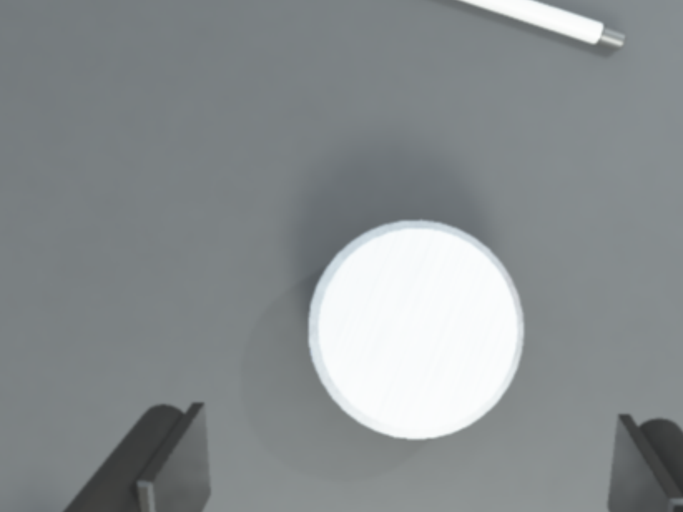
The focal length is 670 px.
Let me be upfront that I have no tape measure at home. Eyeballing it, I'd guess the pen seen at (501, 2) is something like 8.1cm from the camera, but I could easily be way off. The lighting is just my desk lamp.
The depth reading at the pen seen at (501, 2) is 30cm.
